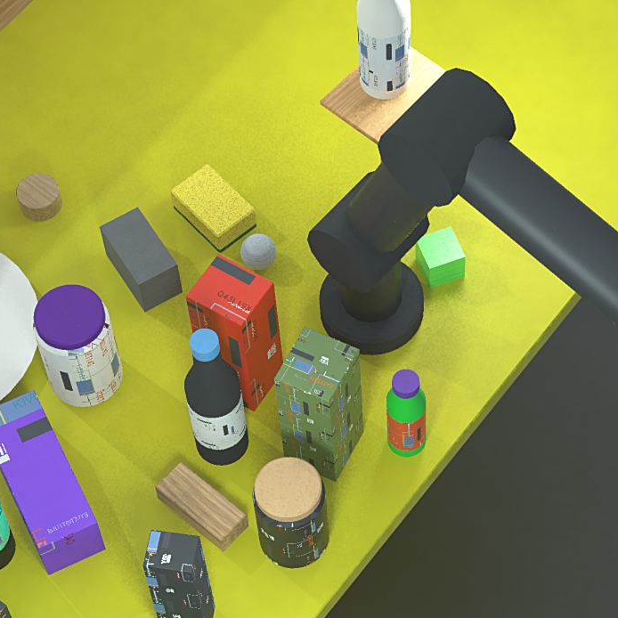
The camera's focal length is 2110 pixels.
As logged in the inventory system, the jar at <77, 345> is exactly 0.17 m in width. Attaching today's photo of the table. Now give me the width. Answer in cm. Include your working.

Real size ≈ 17.0 cm (given)
Answer: 17.0 cm
